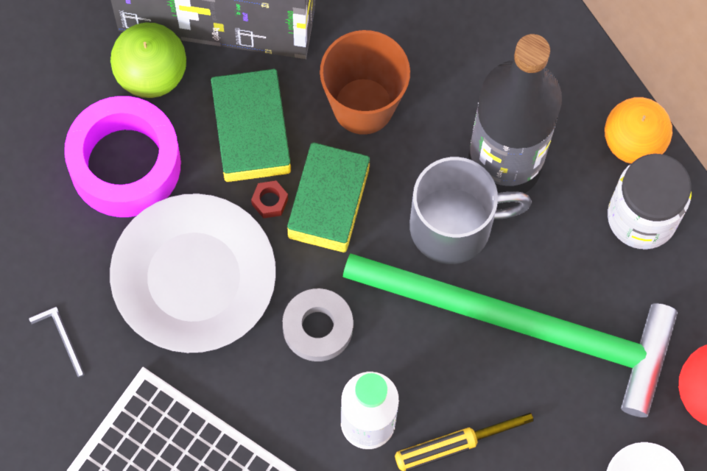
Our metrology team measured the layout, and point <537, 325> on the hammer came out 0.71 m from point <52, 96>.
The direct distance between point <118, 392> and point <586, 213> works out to 0.65 m.
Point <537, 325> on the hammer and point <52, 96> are 0.71 m apart.
